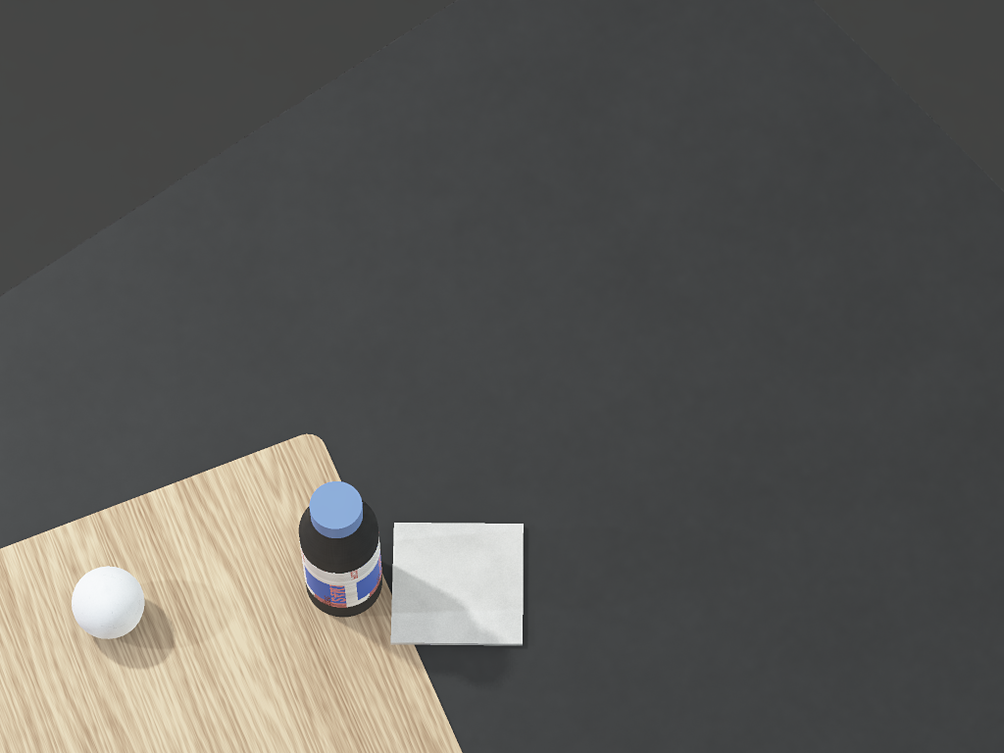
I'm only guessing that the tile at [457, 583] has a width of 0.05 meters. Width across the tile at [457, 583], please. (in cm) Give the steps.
Depth ≈ 181.7 cm
Edges: (392, 583), (522, 584)
Span in pixels = √((522 − 392)² + (584 − 583)²) = 130 px
Focal length ≈ 3030 px
Actual span = depth × span in pixels / focal length = 181.7 × 130 / 3030 = 7.8 cm
